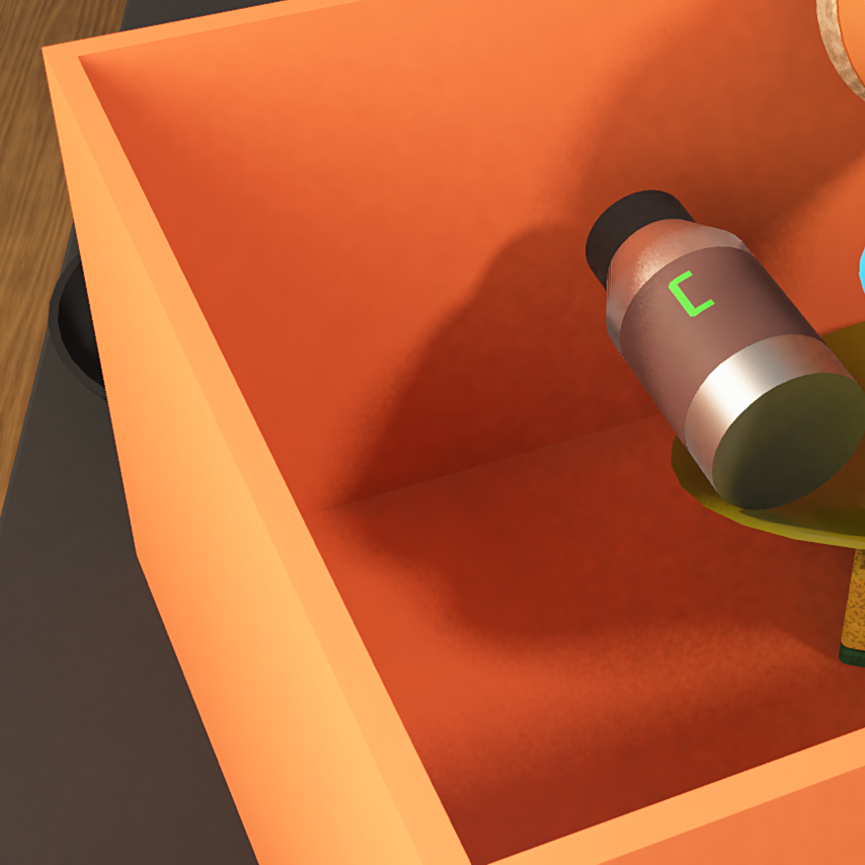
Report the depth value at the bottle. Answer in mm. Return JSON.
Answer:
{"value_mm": 468}
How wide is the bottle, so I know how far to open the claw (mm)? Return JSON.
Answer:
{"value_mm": 42}
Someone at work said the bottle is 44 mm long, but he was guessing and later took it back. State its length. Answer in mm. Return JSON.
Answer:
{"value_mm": 94}
